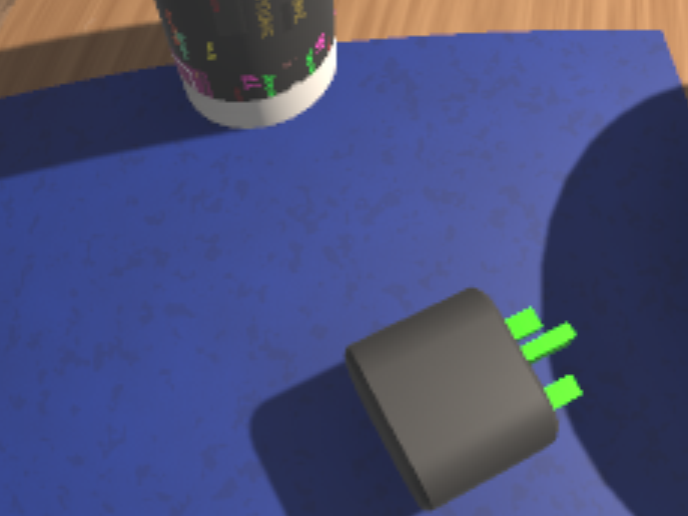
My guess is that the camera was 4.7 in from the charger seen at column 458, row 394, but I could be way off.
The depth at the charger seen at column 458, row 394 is 6.2 in.
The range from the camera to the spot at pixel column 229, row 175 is 9 in.
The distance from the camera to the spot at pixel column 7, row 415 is 8 in.
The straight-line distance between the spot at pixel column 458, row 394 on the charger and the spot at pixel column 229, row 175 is 4.4 in.
